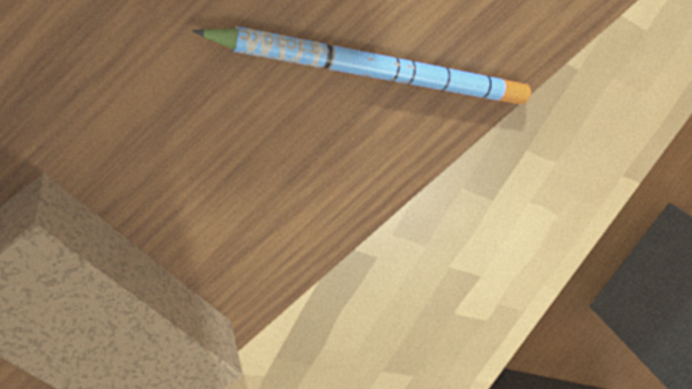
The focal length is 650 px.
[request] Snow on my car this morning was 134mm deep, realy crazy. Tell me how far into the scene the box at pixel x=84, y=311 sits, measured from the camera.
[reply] 219mm
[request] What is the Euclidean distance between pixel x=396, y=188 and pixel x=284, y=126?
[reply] 59mm
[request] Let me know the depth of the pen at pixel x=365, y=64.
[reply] 234mm
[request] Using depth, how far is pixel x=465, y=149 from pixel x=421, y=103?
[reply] 33mm
